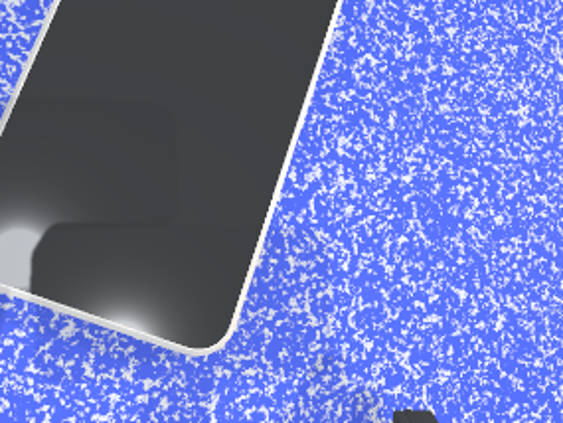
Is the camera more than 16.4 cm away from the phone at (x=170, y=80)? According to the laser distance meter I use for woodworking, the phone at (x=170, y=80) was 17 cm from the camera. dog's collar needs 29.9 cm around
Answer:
yes
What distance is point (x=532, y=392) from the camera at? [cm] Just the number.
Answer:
20.8
